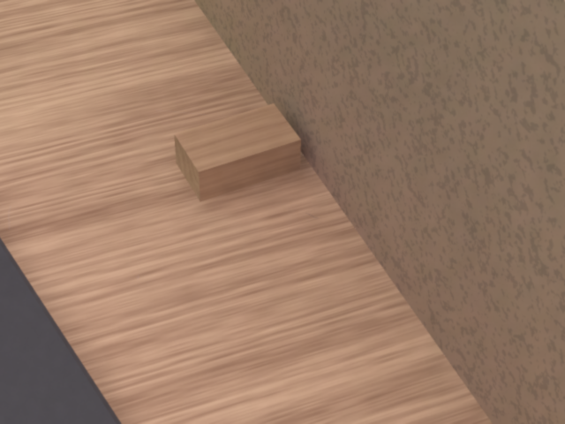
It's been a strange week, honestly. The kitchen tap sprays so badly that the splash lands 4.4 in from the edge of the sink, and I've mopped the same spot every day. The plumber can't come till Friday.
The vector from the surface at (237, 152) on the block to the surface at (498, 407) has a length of 6 in.
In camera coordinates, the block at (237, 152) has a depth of 19.2 in.
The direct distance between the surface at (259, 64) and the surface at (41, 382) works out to 7.3 in.
